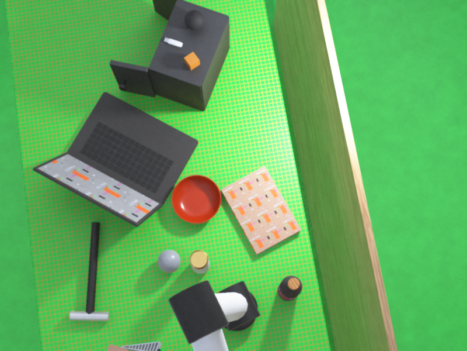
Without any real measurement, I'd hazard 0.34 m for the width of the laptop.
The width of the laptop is 0.33 m.
